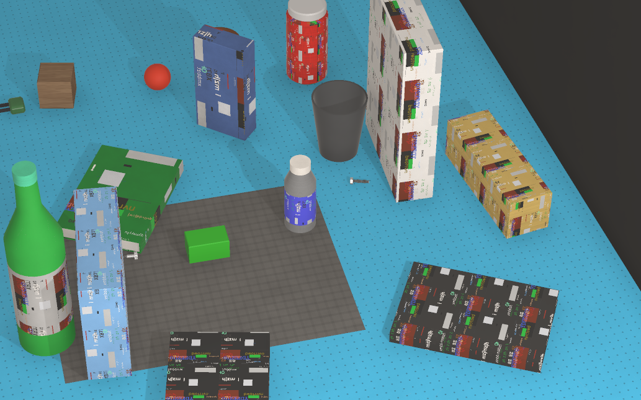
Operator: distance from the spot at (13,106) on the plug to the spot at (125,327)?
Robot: ~2 feet
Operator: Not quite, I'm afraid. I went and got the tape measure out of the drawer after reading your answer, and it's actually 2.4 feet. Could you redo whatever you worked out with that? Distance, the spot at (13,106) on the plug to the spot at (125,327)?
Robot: 2.4 feet
